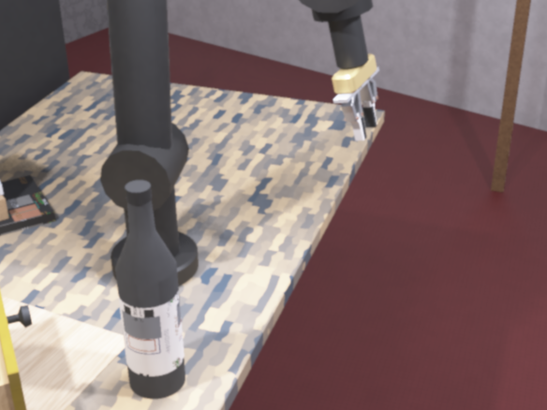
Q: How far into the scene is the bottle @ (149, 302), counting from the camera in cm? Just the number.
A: 108.2
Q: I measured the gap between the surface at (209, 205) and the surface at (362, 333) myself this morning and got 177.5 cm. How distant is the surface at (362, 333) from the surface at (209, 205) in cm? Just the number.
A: 177.5
